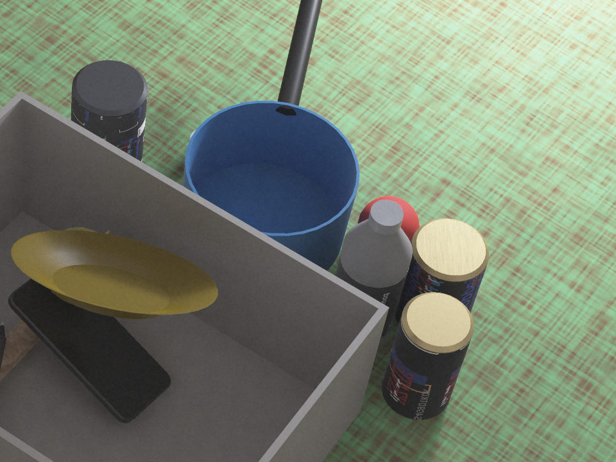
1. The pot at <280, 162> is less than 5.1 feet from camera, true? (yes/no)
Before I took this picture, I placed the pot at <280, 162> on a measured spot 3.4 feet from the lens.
Yes.
